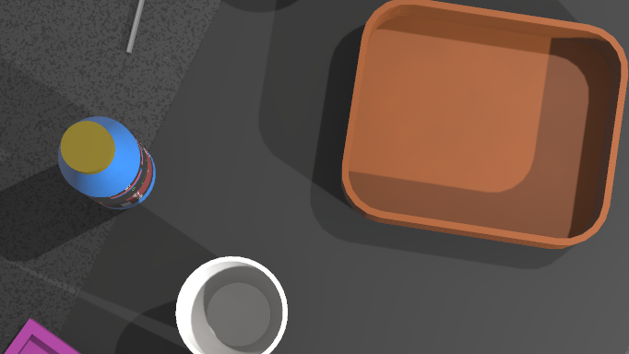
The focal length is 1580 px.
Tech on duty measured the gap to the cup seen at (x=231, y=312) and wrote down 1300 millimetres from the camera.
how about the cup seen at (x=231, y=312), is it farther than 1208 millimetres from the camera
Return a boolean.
True
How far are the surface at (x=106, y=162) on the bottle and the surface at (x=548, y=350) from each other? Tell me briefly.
410 millimetres
